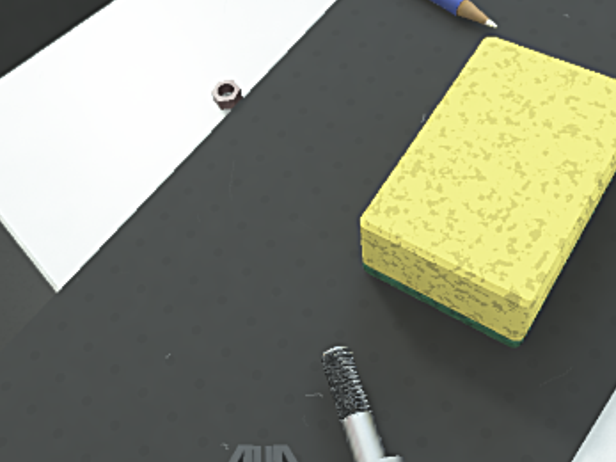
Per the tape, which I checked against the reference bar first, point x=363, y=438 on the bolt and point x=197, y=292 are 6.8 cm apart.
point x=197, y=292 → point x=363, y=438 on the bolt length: 6.8 cm
